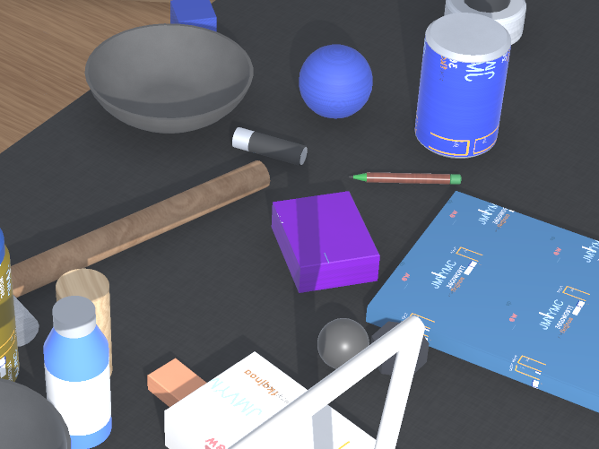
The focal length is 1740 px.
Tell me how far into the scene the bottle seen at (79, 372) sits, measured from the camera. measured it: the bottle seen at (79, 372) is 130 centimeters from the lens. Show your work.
Distance from the camera ≈ 130.0 cm (from the question)
Answer: 130.0 cm
